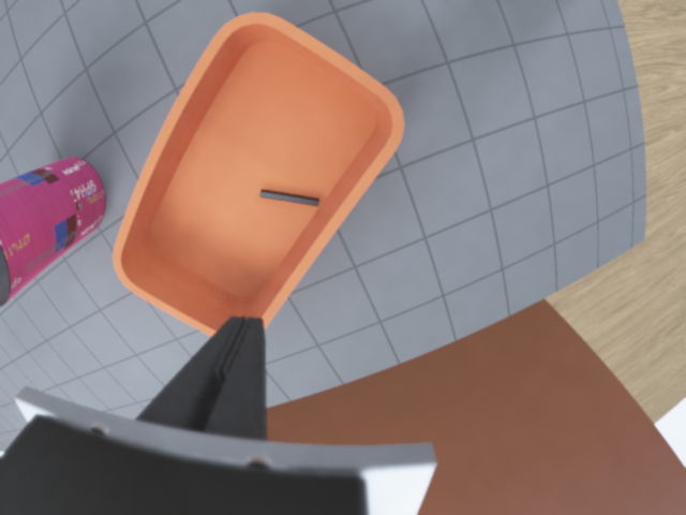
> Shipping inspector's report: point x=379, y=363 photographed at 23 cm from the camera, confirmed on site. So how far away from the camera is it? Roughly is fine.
23 cm
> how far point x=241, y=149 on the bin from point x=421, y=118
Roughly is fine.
9 cm
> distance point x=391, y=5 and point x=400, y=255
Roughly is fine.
14 cm
